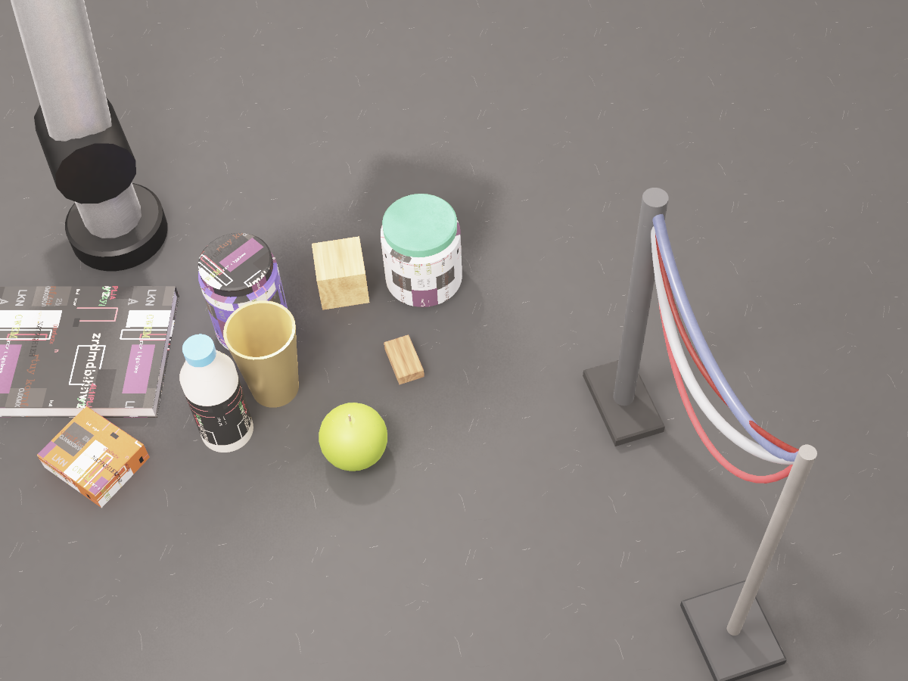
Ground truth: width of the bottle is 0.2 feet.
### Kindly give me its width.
0.2 feet

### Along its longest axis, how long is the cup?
0.4 feet

